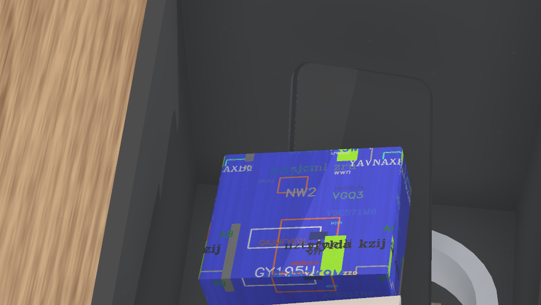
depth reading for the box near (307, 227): 744 mm.
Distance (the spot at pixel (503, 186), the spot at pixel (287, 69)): 154 mm.
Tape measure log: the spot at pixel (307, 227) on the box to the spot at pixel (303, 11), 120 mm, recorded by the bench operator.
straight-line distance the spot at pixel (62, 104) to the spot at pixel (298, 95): 1191 mm.
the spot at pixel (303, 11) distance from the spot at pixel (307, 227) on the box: 120 mm.
